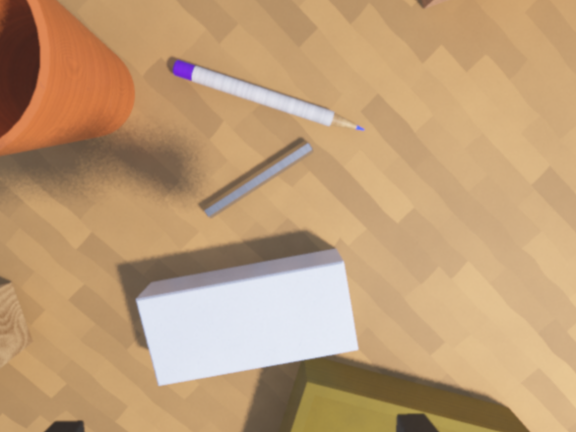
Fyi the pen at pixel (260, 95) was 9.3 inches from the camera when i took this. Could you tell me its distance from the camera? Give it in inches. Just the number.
9.3

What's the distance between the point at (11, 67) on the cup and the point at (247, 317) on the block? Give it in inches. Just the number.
7.2

